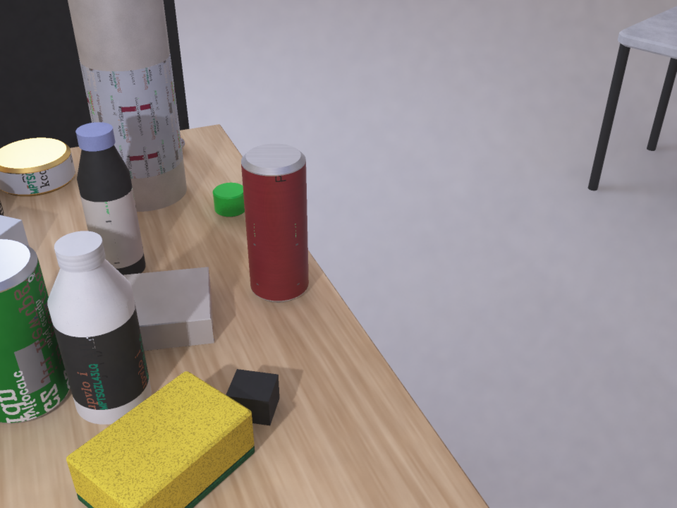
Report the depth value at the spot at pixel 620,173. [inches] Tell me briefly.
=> 87.9 inches or so.
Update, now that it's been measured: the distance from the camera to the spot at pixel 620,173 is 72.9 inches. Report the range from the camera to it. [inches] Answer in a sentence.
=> The camera is 72.9 inches from the spot at pixel 620,173.
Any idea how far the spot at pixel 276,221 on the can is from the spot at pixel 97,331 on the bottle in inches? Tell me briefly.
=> 5.8 inches
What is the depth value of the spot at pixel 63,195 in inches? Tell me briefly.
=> Depth: 26.4 inches.
